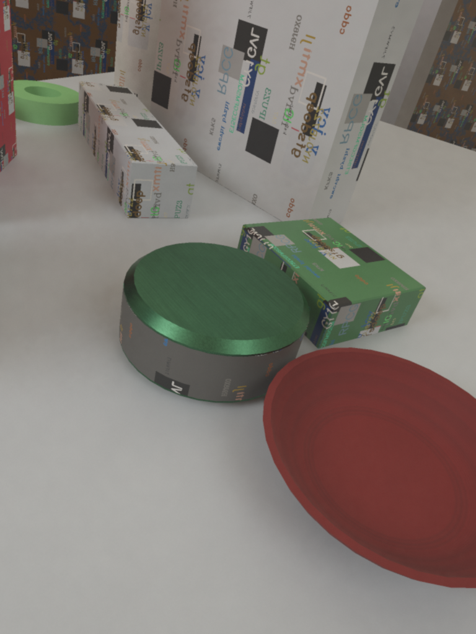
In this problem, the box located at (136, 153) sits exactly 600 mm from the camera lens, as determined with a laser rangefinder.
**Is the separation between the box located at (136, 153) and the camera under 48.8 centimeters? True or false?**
False

